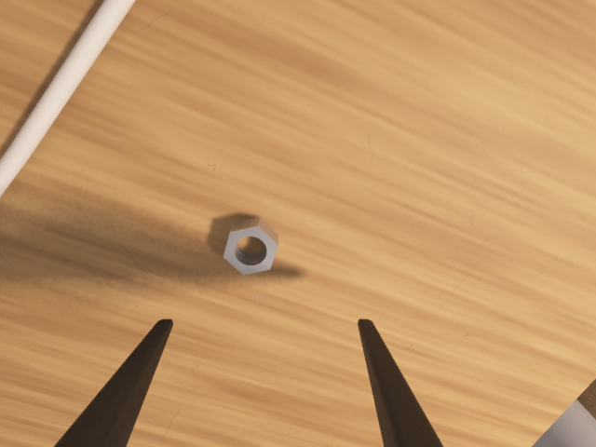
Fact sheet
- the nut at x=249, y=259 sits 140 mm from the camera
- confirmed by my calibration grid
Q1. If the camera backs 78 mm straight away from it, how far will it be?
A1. It works out to 218 mm.

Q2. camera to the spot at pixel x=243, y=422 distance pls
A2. That's 180 mm.

